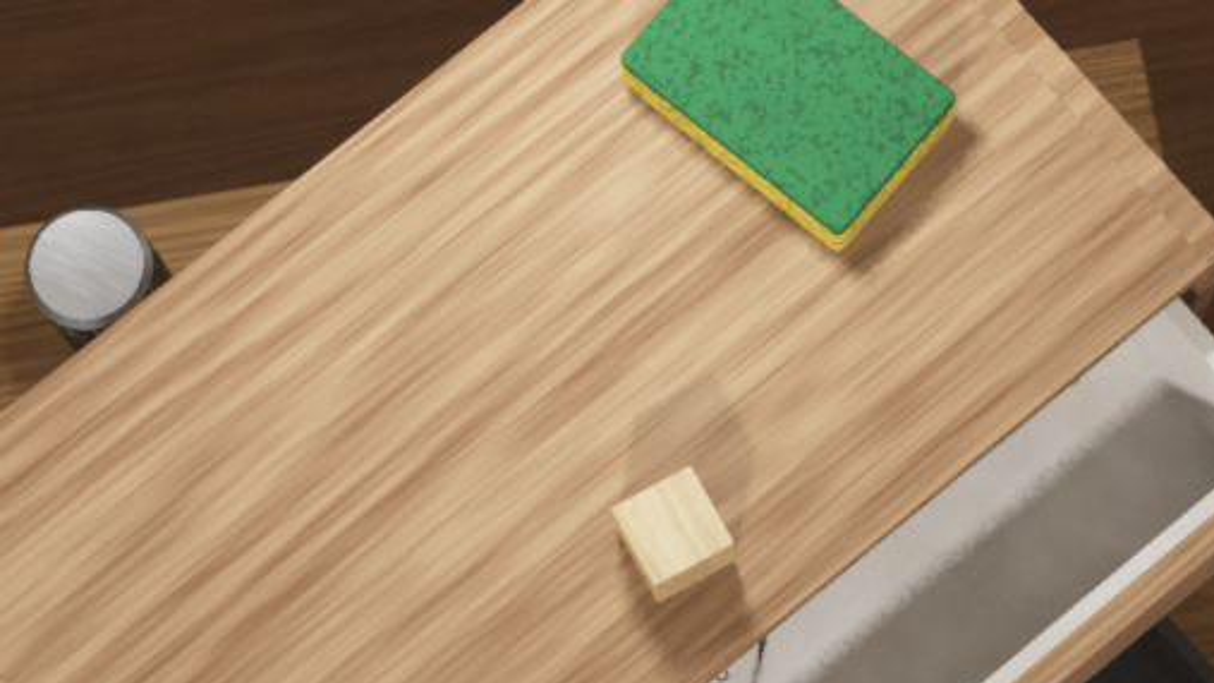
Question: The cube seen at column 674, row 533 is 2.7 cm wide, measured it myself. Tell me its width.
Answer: 2.7 cm wide.

